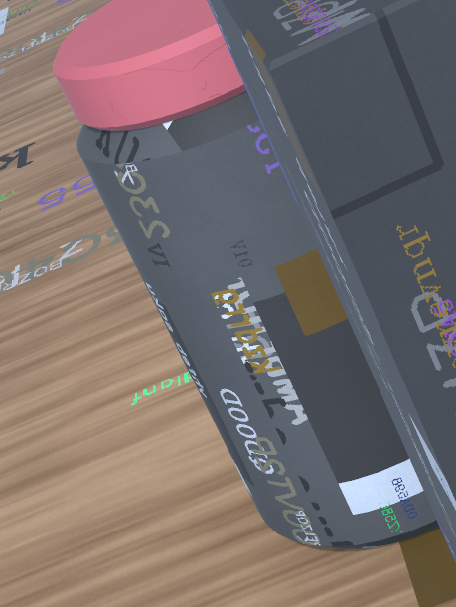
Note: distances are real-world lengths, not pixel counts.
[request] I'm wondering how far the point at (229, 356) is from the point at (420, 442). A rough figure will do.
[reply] 9 cm
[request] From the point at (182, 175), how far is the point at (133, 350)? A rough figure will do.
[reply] 20 cm
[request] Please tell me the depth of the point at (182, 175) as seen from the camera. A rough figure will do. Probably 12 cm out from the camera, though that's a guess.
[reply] 32 cm
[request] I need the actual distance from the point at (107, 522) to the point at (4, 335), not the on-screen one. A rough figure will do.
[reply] 15 cm
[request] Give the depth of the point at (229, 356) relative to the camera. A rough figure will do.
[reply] 34 cm
